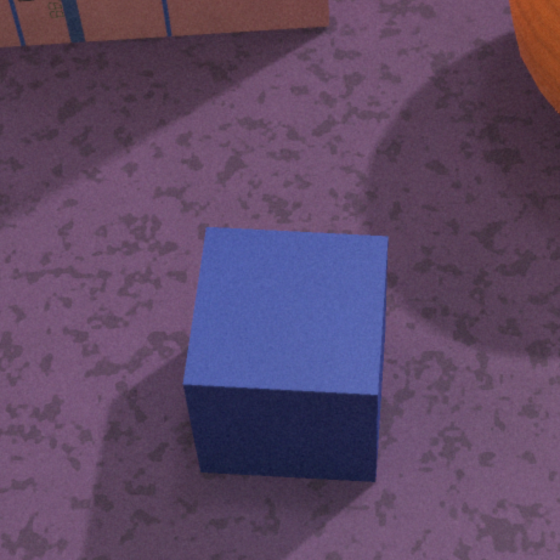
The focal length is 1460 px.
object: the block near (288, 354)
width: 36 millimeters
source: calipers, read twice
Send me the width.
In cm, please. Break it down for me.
Actual span ≈ 3.6 cm, as given
Answer: 3.6 cm
